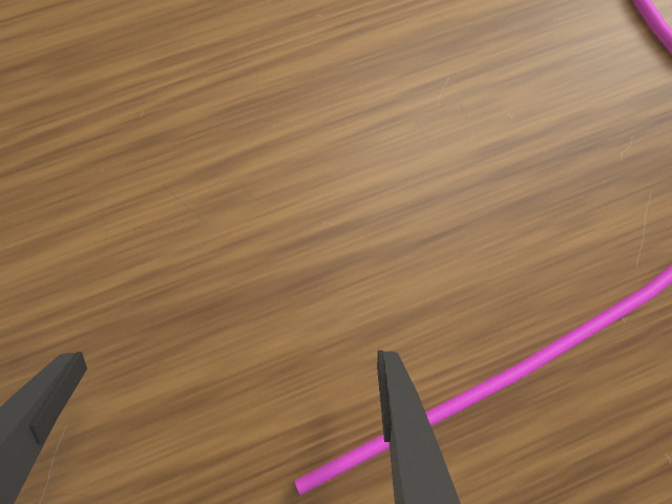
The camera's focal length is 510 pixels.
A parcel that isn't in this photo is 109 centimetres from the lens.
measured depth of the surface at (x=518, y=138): 19 centimetres.
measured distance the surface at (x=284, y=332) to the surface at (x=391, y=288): 4 centimetres.
